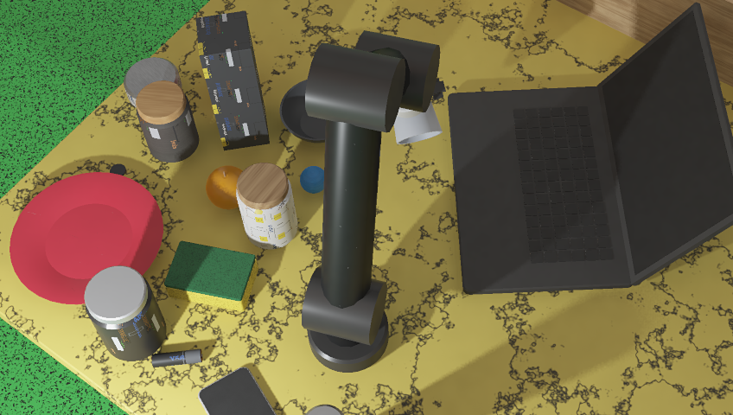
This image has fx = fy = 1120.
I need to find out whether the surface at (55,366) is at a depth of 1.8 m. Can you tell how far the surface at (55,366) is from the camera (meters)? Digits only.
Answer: 2.22
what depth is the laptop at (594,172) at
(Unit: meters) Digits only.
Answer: 1.62
